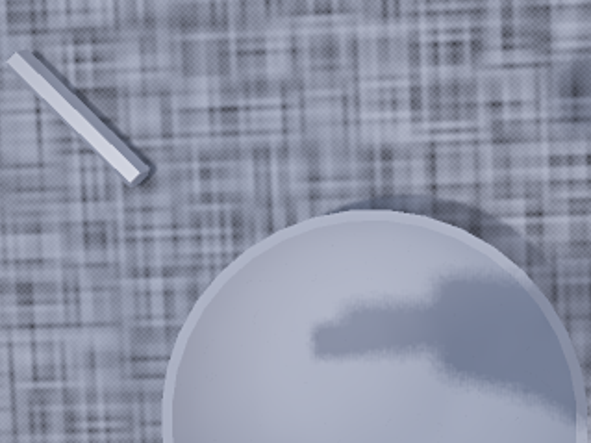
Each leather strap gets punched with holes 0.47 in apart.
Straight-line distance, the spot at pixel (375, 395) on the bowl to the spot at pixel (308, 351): 1 in.
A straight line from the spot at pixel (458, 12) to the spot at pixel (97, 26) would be 4.8 in long.
